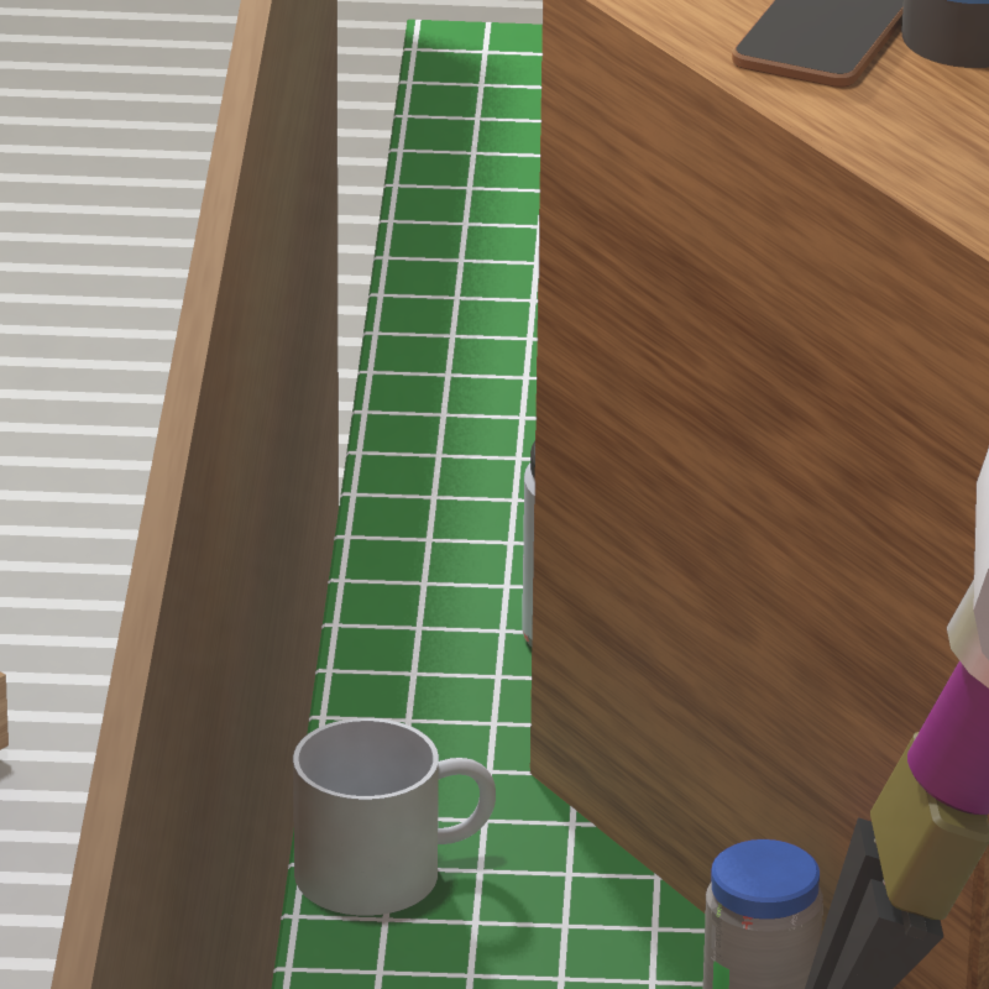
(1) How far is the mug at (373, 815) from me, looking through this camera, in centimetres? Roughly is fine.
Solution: roughly 357 centimeters
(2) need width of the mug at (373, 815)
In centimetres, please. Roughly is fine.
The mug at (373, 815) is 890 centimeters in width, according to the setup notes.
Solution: 890 centimeters can't be right. It looks like about 12 centimeters.
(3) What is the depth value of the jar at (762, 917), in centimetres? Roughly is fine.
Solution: roughly 343 centimeters
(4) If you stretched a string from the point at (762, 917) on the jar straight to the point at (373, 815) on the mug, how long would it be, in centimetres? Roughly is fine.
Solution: roughly 28 centimeters
